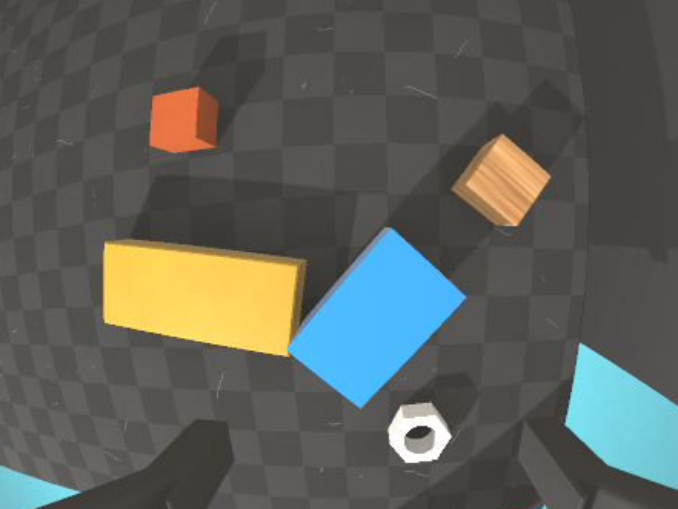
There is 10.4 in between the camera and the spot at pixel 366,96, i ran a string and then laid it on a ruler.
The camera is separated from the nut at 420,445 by 10.8 in.
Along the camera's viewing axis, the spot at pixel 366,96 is 10.4 in out.
